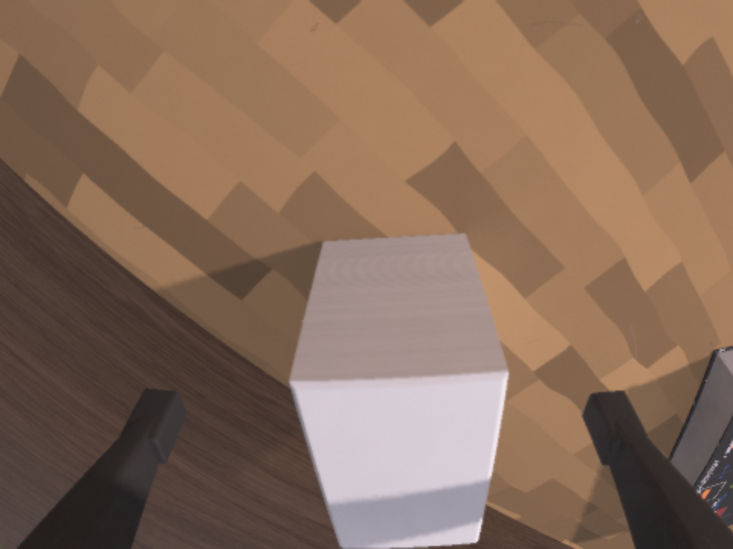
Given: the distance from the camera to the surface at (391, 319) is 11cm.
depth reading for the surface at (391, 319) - 11cm
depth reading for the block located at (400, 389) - 9cm
